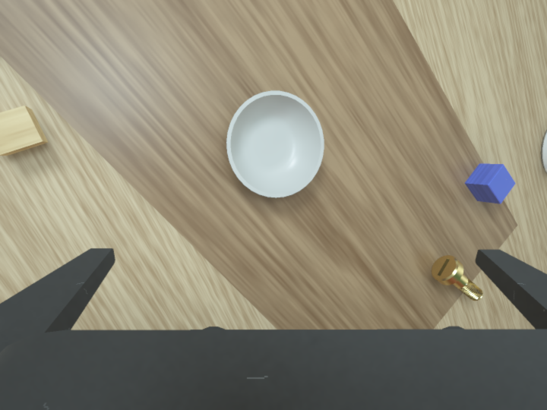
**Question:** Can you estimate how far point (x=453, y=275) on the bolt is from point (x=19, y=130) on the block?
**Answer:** 38.8 centimeters

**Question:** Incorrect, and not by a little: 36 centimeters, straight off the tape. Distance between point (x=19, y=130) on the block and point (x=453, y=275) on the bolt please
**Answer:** 36 centimeters

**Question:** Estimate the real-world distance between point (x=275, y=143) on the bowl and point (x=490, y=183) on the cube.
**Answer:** 21.5 centimeters

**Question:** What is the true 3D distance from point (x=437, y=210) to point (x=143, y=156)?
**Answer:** 27.7 centimeters

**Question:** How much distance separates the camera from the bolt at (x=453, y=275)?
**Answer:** 35.1 centimeters

